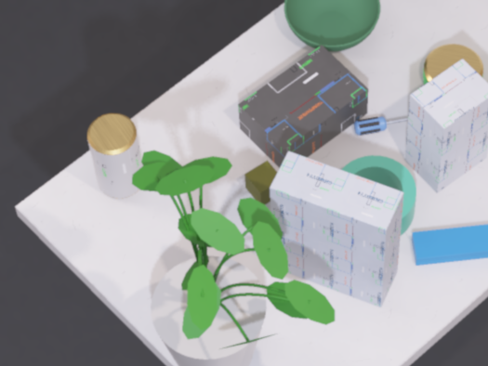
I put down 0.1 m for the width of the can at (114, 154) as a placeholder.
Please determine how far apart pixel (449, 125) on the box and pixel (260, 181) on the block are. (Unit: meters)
approx. 0.28 m
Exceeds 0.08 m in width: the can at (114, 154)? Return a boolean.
false
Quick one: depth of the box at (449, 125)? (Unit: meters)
approx. 2.23 m
